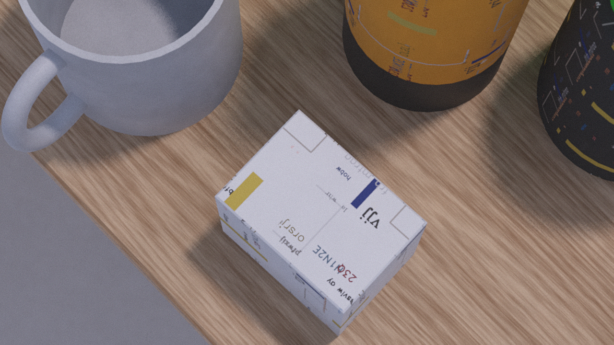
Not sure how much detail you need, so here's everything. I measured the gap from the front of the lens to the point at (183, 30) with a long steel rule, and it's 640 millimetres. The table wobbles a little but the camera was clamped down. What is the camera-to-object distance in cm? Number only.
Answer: 64
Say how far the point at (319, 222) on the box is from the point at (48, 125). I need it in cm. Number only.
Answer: 13.4
